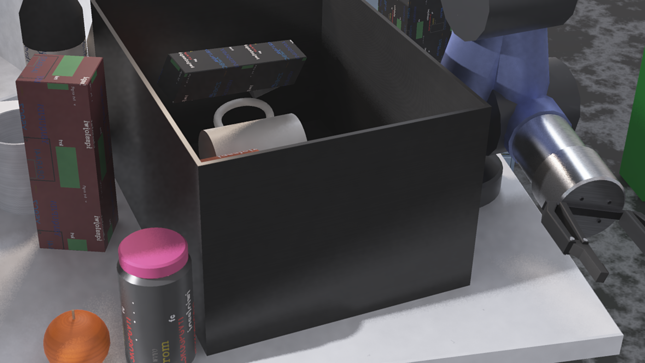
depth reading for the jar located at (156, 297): 0.966 m
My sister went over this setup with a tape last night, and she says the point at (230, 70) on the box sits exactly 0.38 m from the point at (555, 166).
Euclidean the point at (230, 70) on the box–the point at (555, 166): 0.38 m
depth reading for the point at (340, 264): 1.07 m
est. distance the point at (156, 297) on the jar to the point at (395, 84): 0.408 m
